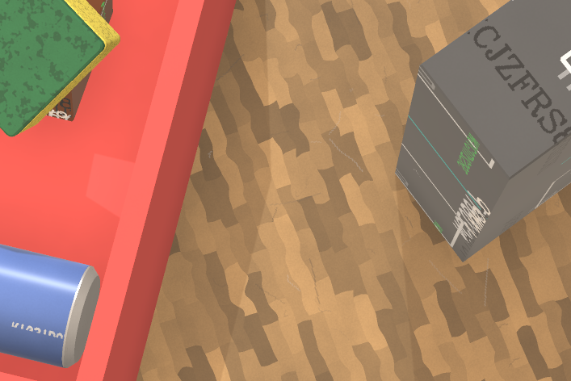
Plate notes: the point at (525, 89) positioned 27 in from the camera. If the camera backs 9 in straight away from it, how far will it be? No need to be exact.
36 in.
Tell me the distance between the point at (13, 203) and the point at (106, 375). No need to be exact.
Around 6 in.
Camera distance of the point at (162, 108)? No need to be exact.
Around 31 in.
